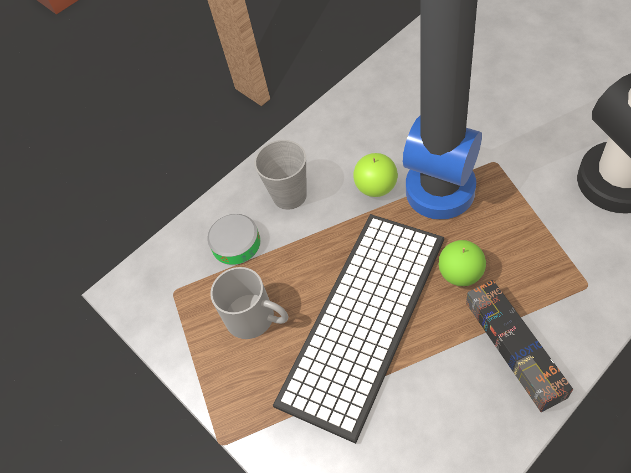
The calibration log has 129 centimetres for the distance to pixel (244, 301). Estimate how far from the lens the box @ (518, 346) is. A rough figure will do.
Depth: 112 centimetres.
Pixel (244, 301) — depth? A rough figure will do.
That's 129 centimetres.
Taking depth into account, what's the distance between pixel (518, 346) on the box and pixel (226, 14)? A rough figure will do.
194 centimetres
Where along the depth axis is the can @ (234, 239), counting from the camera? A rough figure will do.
133 centimetres from the camera.
